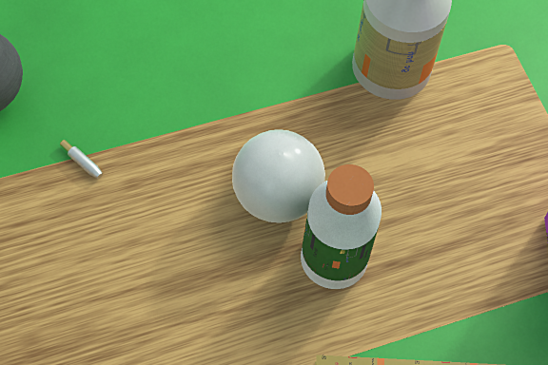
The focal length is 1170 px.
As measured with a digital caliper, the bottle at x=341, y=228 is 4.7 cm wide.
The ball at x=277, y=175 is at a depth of 81.5 cm.
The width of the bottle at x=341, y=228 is 4.7 cm.
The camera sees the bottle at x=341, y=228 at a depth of 77 cm.
